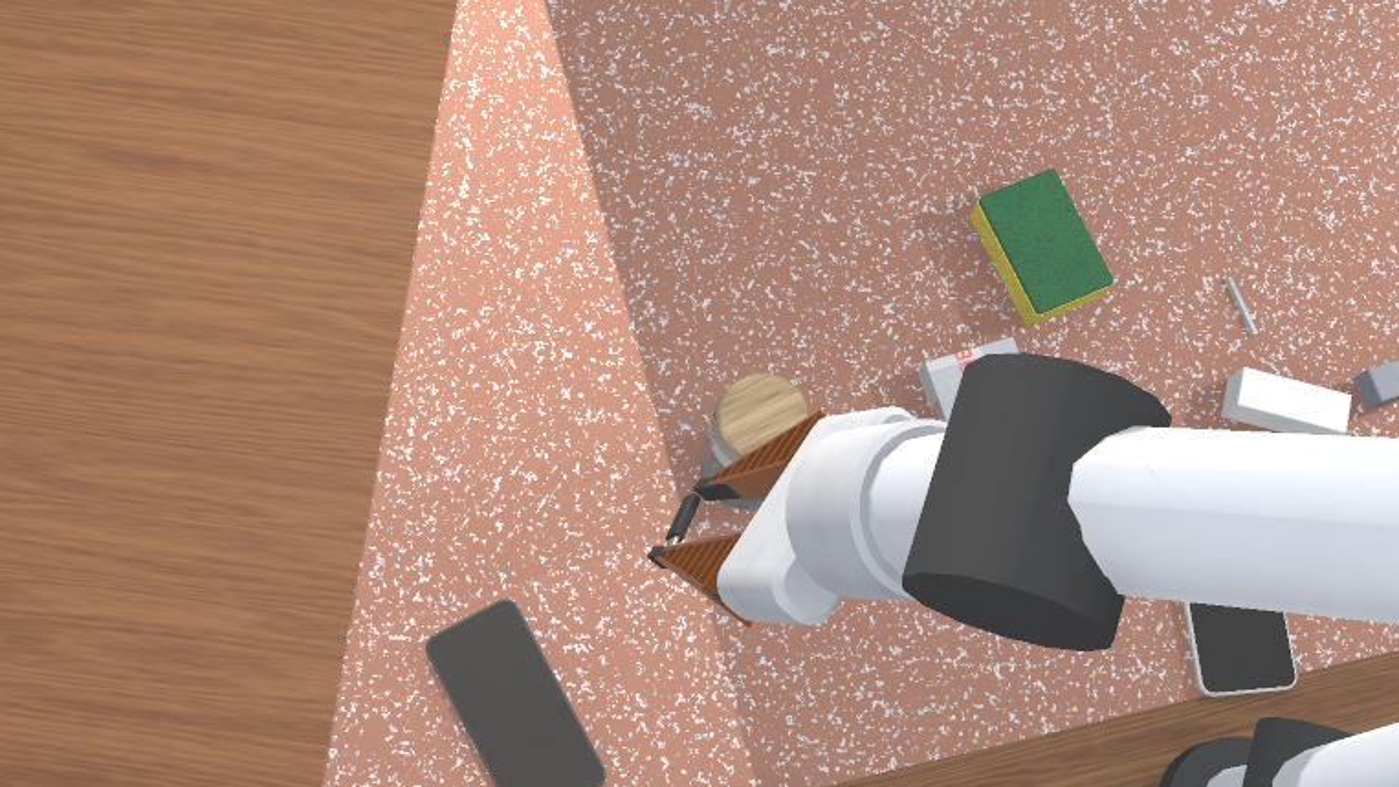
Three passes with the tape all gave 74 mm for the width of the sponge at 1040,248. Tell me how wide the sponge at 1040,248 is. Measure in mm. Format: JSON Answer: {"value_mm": 74}
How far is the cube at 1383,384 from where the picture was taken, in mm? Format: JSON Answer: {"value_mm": 1287}
